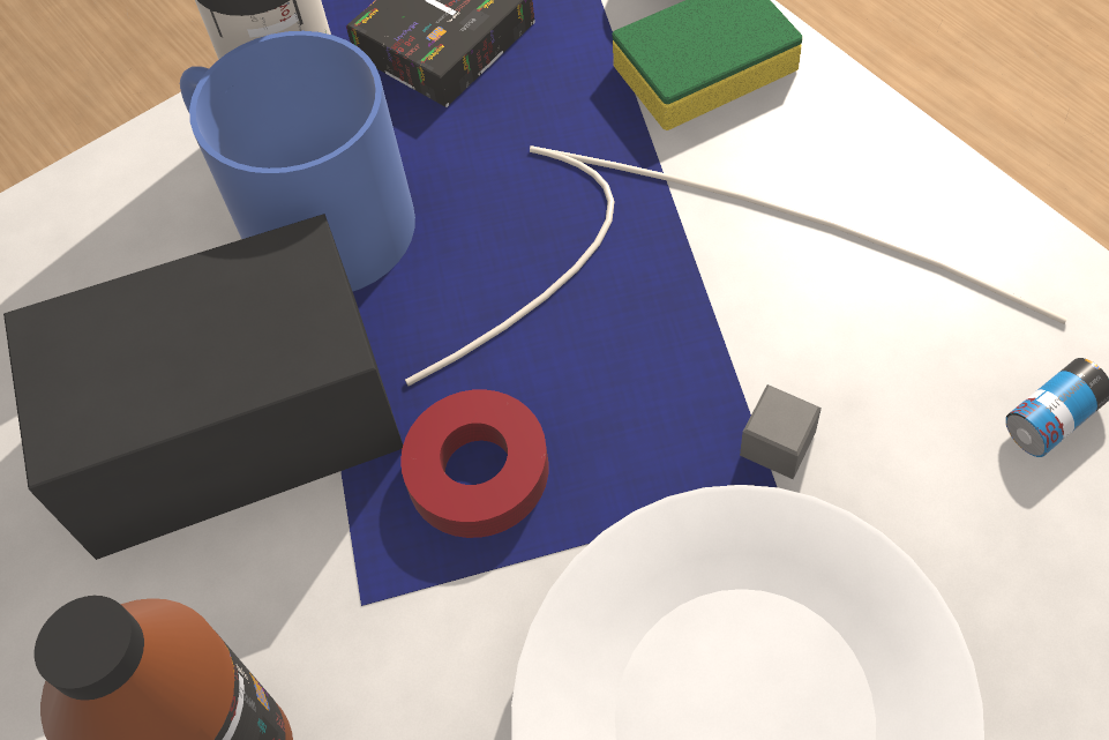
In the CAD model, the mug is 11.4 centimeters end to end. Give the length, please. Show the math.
True span ≈ 11.4 cm (as stated)
So the length is 11.4 cm.
